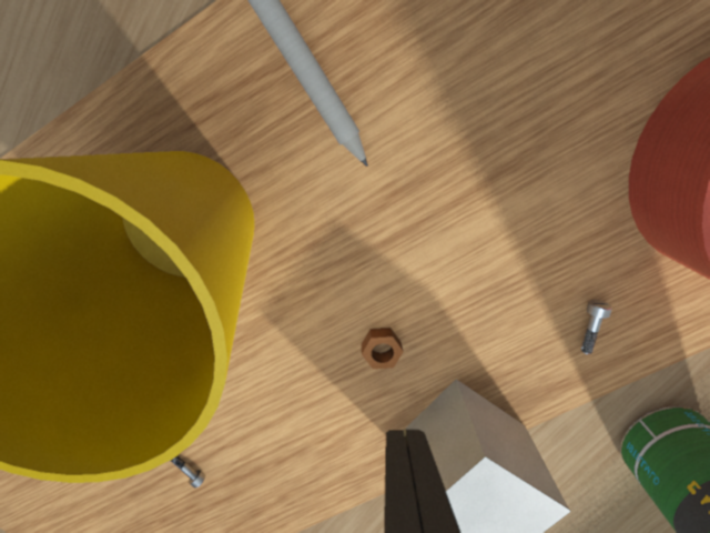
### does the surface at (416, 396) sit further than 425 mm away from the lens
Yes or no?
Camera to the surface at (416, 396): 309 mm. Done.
no

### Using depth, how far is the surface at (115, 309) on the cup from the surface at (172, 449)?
103 mm

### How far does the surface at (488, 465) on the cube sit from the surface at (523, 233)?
133 mm

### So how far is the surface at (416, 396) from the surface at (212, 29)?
253 mm

